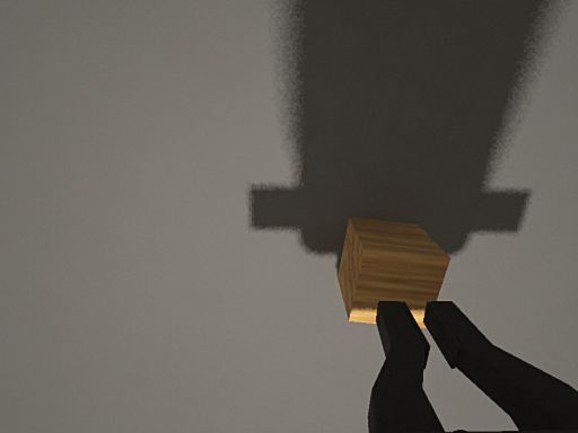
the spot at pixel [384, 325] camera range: 11.2 centimetres
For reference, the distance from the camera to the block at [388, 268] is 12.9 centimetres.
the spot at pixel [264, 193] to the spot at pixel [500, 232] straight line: 11.8 centimetres
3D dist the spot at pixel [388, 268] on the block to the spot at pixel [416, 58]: 8.6 centimetres
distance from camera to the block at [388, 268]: 12.9 centimetres
